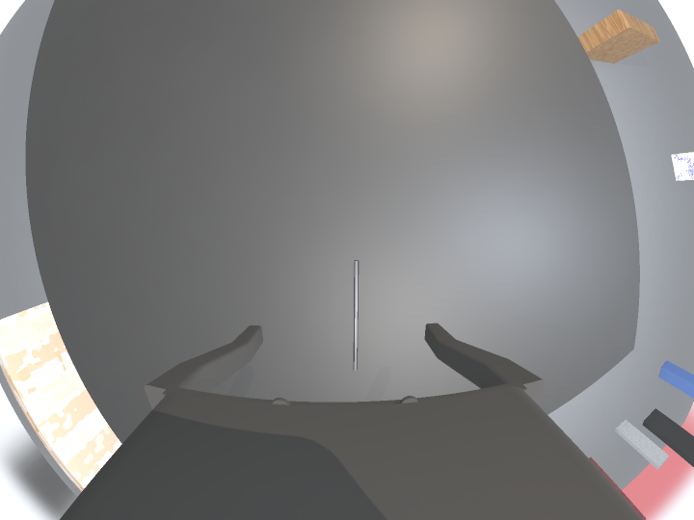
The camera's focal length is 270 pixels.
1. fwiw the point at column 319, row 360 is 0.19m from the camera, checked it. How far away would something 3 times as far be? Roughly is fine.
0.57m.
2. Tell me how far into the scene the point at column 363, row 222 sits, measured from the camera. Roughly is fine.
0.18m.
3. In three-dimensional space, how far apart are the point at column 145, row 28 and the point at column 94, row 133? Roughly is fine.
0.11m.
